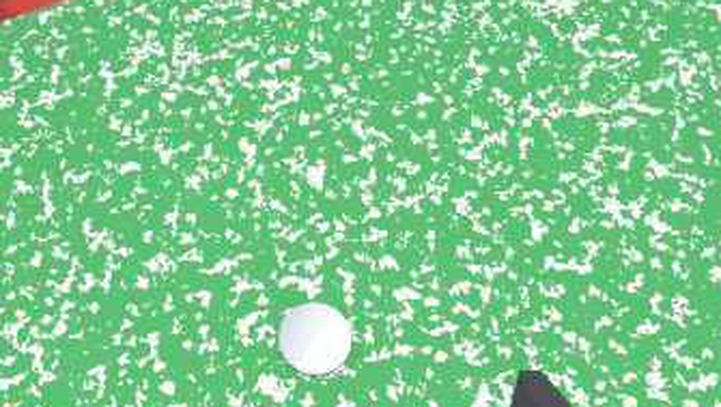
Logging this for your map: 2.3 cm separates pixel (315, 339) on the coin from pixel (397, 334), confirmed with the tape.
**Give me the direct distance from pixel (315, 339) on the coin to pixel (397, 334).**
2.3 cm.

